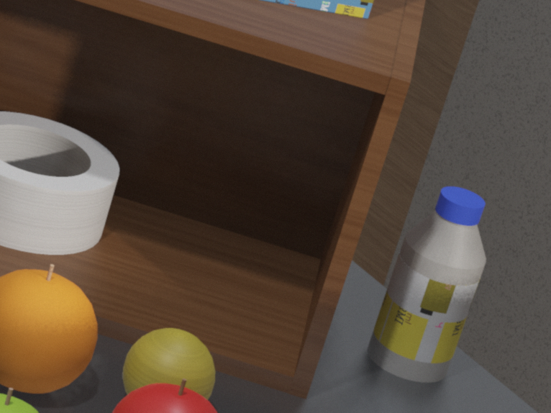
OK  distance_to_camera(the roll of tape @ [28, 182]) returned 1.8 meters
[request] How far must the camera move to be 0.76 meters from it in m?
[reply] 1.04 meters
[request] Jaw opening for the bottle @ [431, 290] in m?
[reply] 0.05 meters
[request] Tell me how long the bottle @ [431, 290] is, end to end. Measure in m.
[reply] 0.13 meters
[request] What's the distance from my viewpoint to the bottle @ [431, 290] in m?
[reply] 1.79 meters
